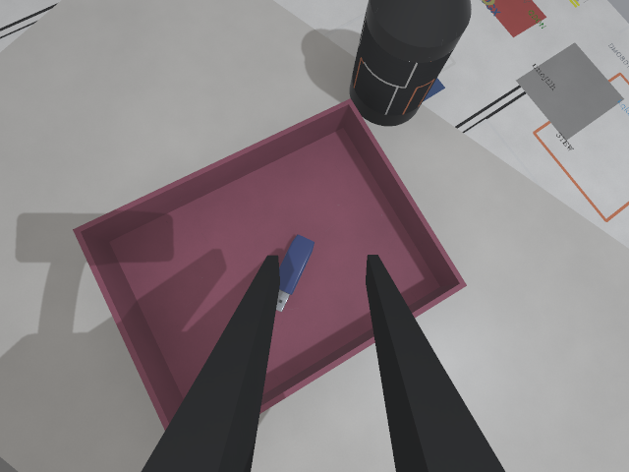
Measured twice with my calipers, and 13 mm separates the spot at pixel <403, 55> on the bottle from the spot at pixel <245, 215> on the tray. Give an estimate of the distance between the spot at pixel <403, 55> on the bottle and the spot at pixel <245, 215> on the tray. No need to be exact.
I think there's been a mix-up: it looks like 13 centimeters, not 13 mm.
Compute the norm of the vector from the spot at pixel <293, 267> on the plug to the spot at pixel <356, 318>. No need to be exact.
5 centimeters
